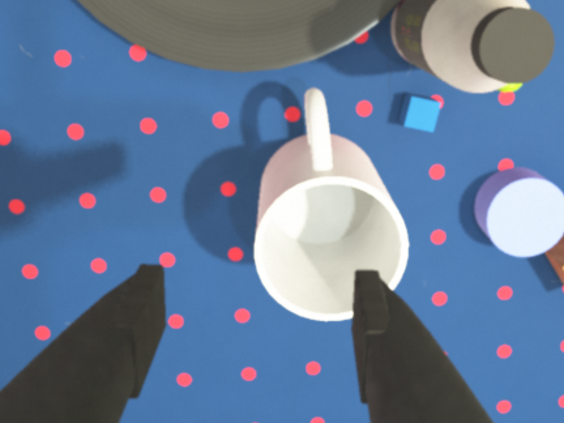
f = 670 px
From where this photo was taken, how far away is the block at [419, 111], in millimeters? approximately 405 millimetres
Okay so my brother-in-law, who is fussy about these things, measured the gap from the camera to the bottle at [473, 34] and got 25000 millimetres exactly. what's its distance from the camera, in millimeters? About 269 millimetres, going by the photo. Is 25000 millimetres a typo?
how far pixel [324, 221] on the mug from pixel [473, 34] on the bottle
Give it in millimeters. approximately 197 millimetres
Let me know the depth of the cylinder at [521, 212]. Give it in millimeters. approximately 415 millimetres
